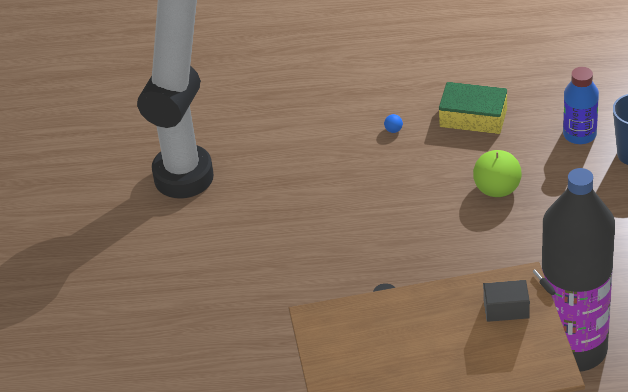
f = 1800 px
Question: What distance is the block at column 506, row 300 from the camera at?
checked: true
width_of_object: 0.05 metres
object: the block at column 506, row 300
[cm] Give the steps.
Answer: Real span = 5.0 cm (your figure)
Edge pixels: (483, 302), (528, 299)
Apparent span = sqrt((528 - 483)^2 + (302 - 299)^2) = 45 px
Distance = focal length * real span / apparent span = 1800 * 5.0 / 45 = 200.0 cm
